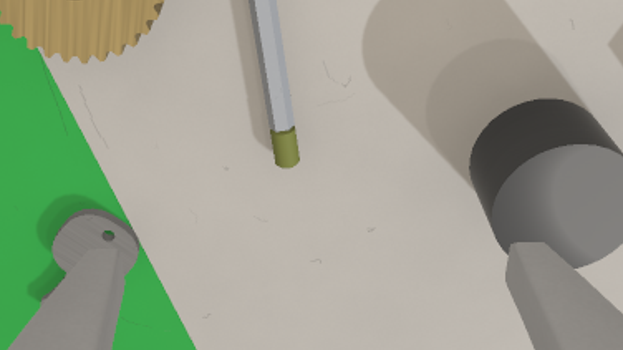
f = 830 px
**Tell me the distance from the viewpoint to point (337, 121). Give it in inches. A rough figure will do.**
9 inches

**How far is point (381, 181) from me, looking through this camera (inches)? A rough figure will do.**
10 inches

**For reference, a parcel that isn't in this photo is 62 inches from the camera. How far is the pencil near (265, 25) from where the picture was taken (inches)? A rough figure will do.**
8 inches

